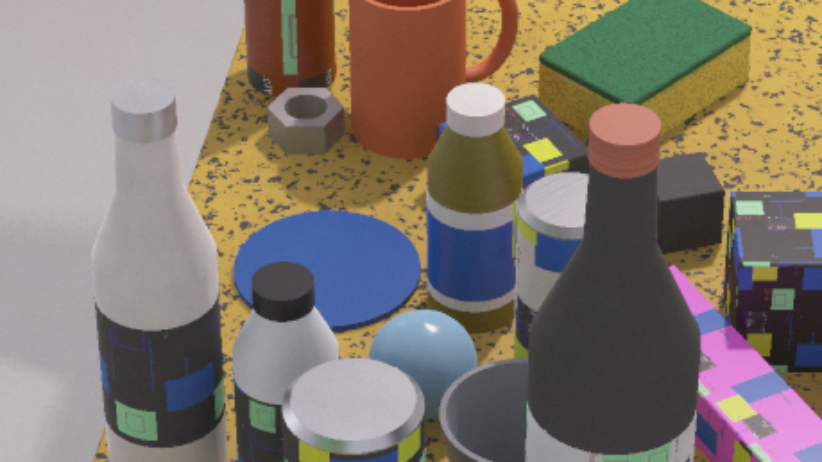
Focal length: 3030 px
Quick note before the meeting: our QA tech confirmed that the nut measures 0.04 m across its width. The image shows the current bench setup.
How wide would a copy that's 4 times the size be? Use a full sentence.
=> Going by the figure you gave, it's 0.16 m.
